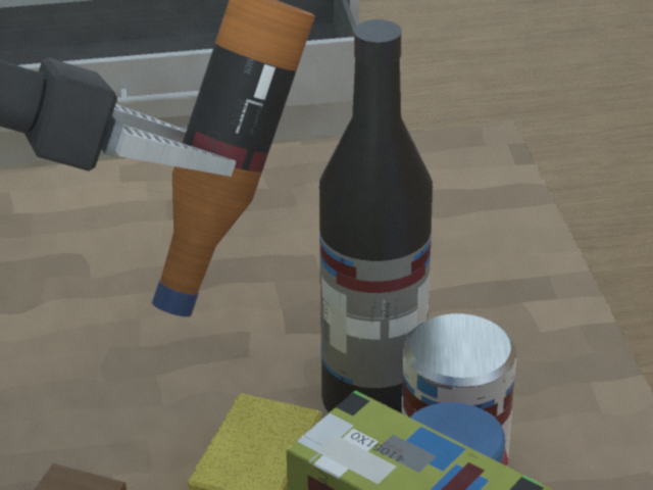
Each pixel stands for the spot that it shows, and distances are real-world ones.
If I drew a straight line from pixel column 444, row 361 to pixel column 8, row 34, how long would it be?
approx. 180.1 centimeters
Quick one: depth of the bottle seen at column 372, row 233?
approx. 105.8 centimeters
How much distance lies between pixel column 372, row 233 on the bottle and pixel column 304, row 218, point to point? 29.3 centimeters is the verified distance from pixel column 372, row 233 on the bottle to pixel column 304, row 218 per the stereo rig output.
29.3 centimeters
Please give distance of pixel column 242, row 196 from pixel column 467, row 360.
approx. 18.5 centimeters
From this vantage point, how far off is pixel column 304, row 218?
approx. 125.6 centimeters
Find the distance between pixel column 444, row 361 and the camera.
approx. 95.8 centimeters
